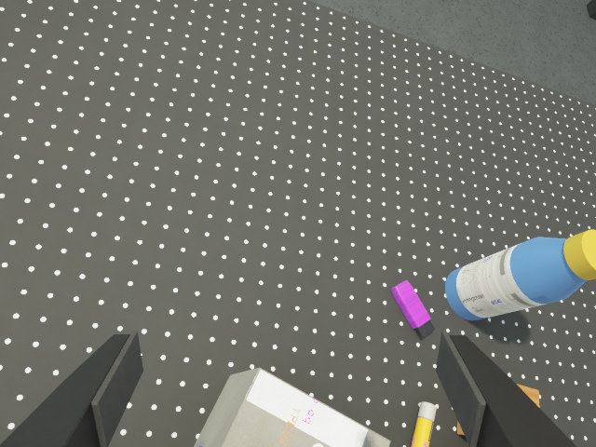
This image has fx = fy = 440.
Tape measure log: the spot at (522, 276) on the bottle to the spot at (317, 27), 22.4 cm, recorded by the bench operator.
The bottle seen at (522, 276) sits 22.4 cm from the camera.
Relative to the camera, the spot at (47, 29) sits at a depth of 24.9 cm.
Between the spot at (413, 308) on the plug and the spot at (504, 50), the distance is 139.6 cm.
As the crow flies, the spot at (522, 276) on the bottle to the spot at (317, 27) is 22.4 cm.
